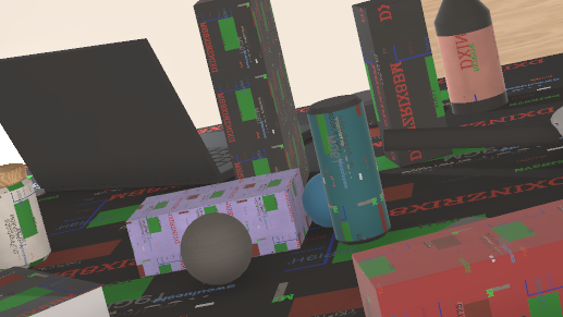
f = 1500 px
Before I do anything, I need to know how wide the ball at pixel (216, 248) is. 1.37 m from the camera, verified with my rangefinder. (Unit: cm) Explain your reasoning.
Depth ≈ 137.0 cm, as given
Endpoints: (181, 248), (252, 248)
Apparent size = 252 − 181 = 71 px
Actual size = depth × apparent size ÷ focal length = 137.0 × 71 ÷ 1500 = 6.5 cm
